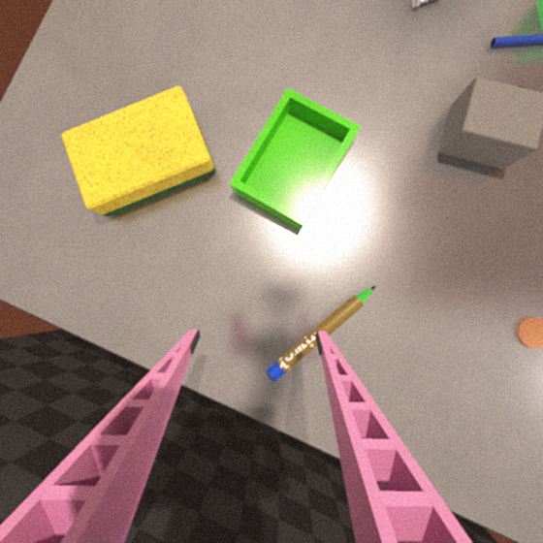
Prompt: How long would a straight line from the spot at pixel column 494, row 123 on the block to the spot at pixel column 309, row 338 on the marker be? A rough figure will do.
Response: Roughly 21cm.

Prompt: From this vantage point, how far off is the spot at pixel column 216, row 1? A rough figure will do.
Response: It's about 26cm away.

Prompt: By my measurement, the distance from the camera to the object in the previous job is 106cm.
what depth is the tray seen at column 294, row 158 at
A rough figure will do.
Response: The depth is 24cm.

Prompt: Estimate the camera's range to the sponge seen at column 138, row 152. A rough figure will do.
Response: The camera is 23cm from the sponge seen at column 138, row 152.

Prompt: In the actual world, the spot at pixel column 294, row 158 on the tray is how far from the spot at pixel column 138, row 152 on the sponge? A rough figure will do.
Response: They're about 12cm apart.

